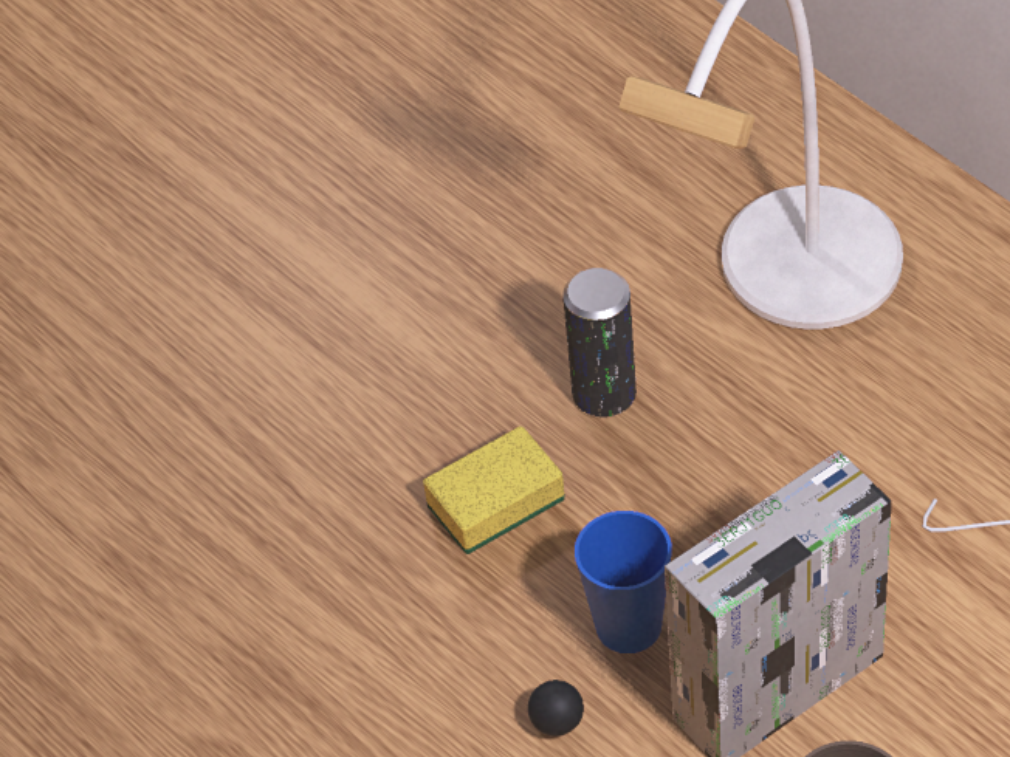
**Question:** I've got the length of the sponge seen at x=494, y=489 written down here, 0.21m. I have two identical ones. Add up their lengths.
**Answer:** 0.42m

